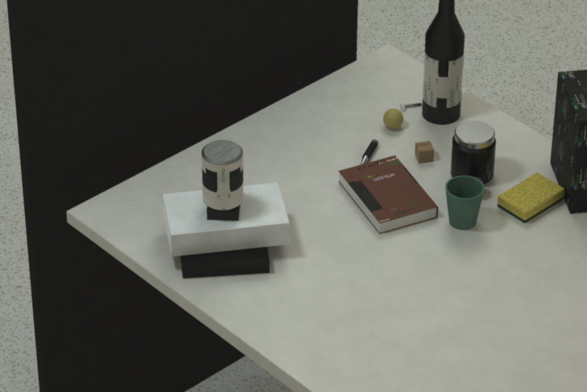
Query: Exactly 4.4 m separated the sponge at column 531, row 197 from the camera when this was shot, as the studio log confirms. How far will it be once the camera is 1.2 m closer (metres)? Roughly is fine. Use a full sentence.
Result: It works out to 3.2 m.
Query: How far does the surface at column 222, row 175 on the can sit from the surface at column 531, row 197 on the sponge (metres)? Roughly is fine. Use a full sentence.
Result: The vector from the surface at column 531, row 197 on the sponge to the surface at column 222, row 175 on the can has a length of 0.6 m.
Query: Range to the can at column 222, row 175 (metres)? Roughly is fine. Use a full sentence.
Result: The can at column 222, row 175 has a depth from the camera of 4.2 m.
